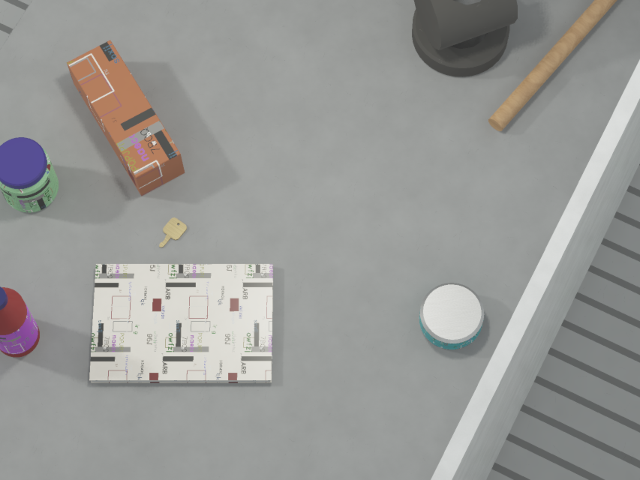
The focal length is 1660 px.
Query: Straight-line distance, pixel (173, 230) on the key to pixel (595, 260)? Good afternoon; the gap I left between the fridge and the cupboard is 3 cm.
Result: about 106 cm
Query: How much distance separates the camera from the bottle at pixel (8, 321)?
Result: about 211 cm
